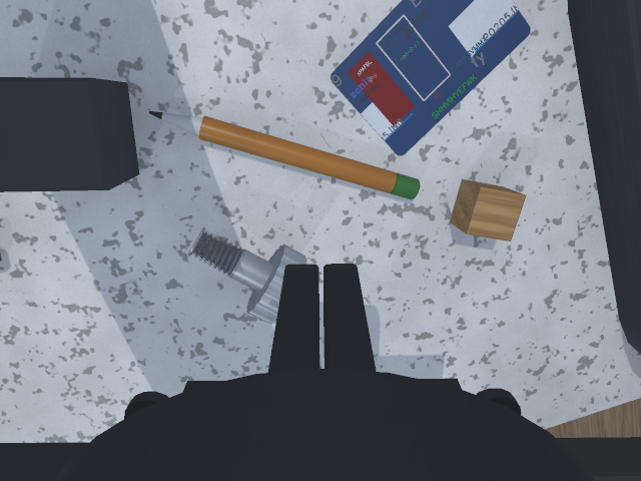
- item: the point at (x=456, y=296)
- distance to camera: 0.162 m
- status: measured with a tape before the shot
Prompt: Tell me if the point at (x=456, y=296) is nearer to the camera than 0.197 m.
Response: yes

